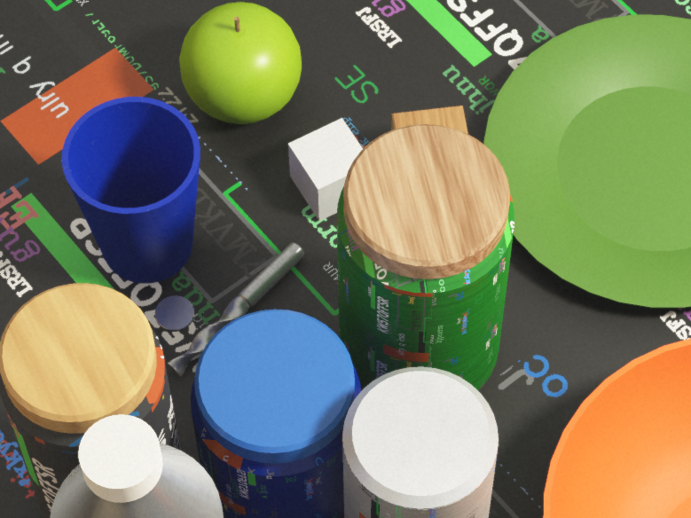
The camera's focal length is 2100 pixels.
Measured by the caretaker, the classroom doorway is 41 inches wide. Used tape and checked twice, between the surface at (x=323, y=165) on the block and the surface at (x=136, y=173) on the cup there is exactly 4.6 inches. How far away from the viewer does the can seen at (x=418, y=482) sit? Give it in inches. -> 42.7 inches
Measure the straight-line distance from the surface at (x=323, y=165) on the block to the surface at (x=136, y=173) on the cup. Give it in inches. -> 4.6 inches
